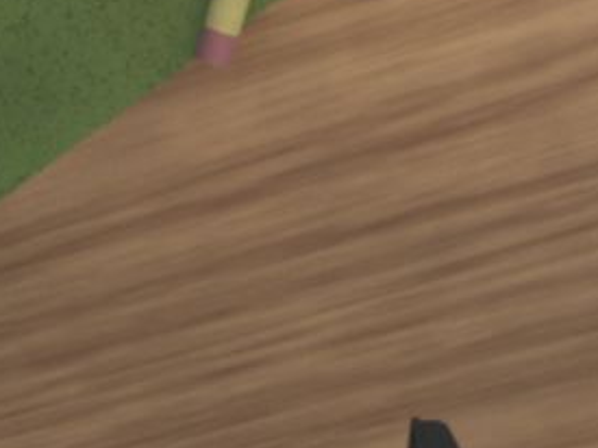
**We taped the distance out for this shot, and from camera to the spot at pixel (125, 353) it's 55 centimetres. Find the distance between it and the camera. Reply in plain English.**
55 centimetres.

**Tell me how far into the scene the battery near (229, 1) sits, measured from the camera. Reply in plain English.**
That's 47.1 centimetres.

